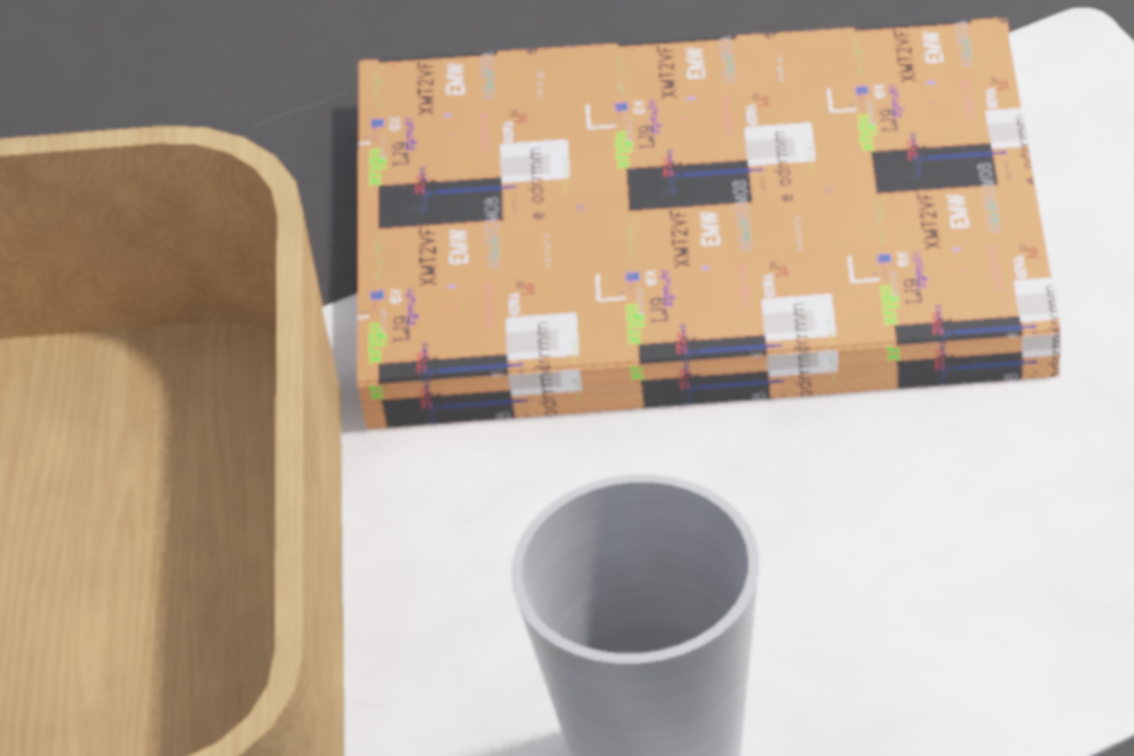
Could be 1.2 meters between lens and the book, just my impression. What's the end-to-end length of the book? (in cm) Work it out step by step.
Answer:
Distance ≈ 110.8 cm
Edge pixels: (359, 245), (1037, 194)
Size in the image = √((1037 - 359)² + (245 - 194)²) = 680 px
Focal length ≈ 3300 px
True size = distance × size in the image / focal length = 110.8 × 680 / 3300 = 22.8 cm
